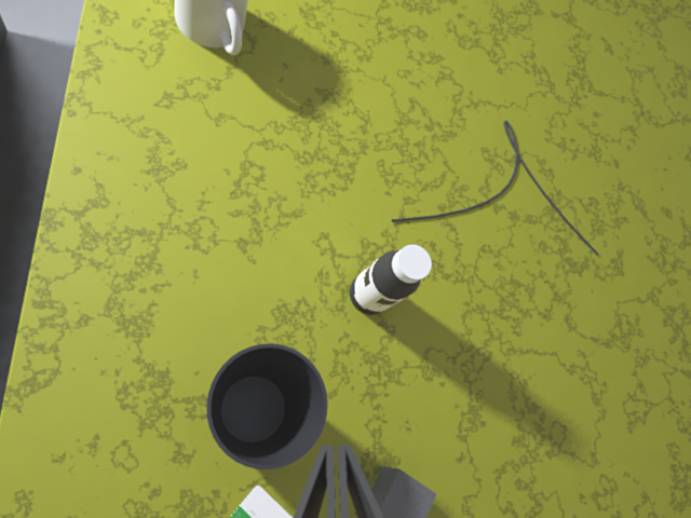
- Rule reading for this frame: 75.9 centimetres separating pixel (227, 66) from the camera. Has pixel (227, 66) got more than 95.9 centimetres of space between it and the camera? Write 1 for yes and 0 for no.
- 0
